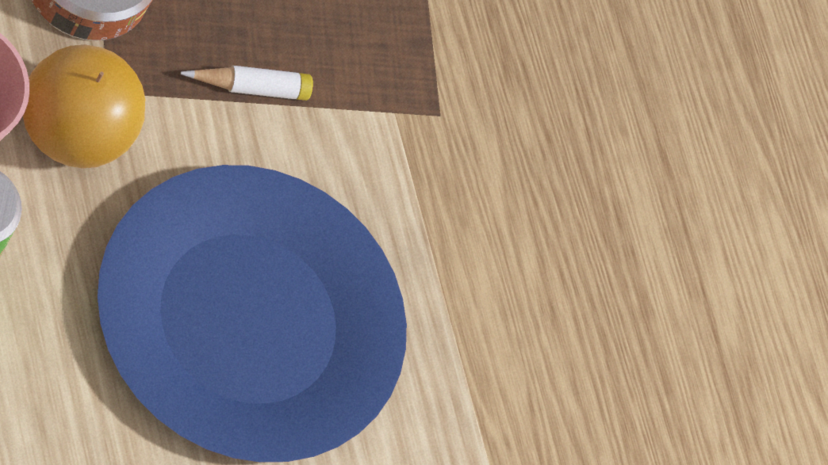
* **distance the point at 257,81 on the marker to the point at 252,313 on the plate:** 0.5 feet
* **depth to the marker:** 6.5 feet
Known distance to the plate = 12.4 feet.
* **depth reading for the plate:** 12.4 feet
